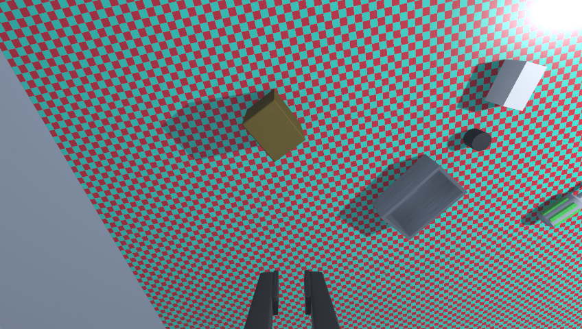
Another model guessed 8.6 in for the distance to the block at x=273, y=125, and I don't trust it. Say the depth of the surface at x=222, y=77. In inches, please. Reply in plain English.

I'd say 13.3 in.

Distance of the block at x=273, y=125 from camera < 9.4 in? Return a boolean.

False

